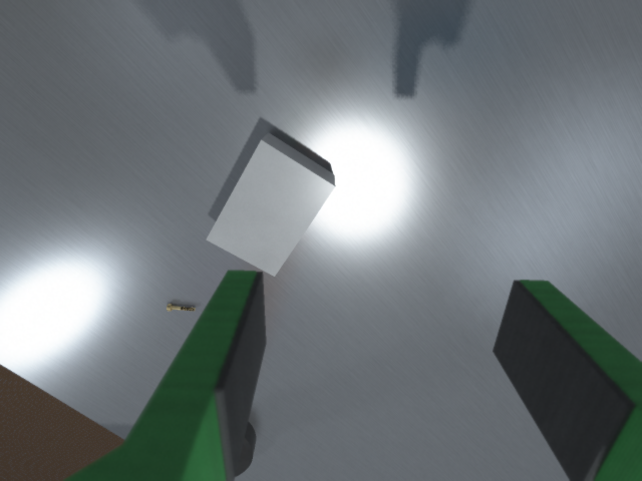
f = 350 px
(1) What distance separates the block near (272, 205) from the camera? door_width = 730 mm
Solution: Close to 217 mm.
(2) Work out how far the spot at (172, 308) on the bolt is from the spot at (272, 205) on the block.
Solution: I get 131 mm.
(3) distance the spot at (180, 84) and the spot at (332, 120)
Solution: Close to 94 mm.
